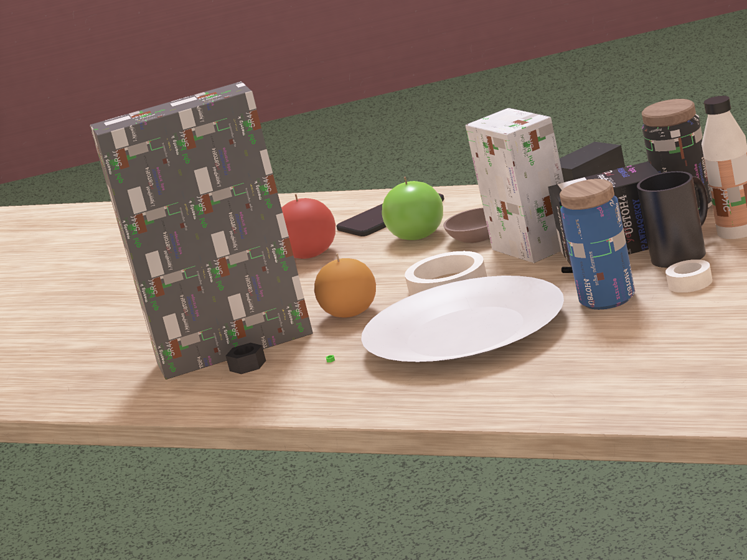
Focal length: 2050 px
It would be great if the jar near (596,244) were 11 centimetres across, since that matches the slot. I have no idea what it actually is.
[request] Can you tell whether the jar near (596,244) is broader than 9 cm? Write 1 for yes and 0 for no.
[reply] 0
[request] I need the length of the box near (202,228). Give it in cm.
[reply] 30 cm
